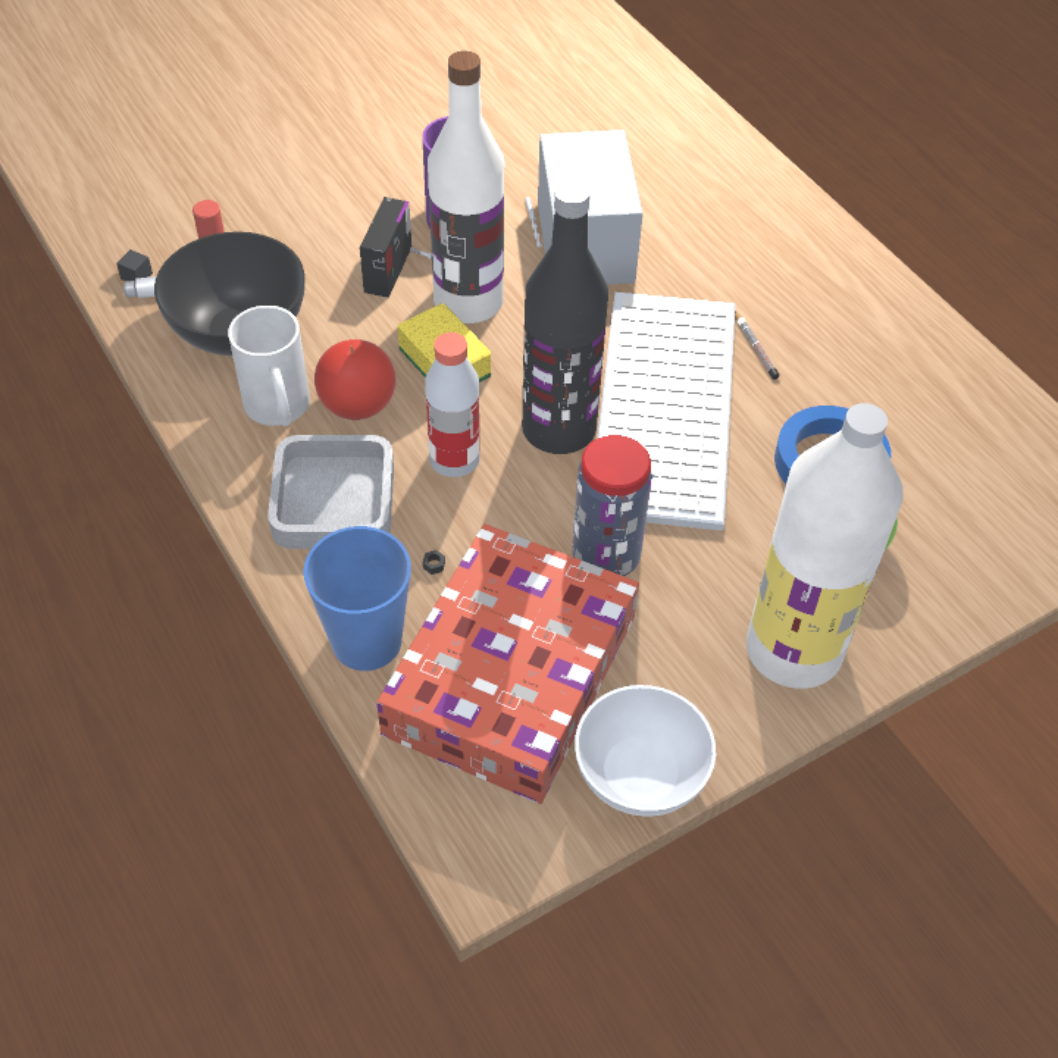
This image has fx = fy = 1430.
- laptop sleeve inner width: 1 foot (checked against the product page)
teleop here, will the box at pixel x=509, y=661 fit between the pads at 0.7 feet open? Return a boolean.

True

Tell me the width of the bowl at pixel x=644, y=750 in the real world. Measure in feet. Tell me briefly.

0.4 feet wide.

